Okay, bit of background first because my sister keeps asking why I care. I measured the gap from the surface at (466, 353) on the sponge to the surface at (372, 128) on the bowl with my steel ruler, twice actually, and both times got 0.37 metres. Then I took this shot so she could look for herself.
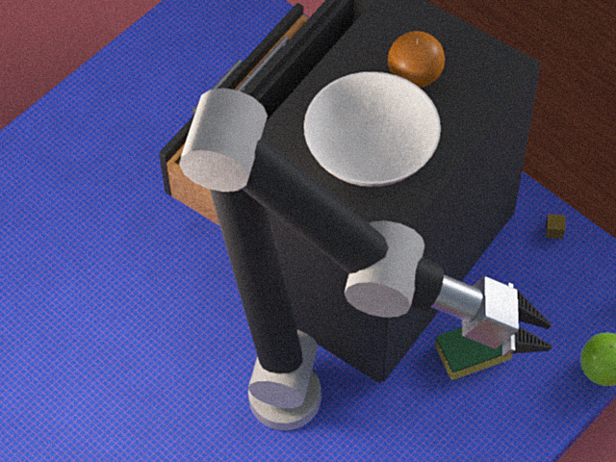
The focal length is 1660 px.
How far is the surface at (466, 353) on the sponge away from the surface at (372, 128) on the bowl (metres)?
0.37 metres.
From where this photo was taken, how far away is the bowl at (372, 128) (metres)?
2 metres.
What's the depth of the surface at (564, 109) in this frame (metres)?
2.76 metres.
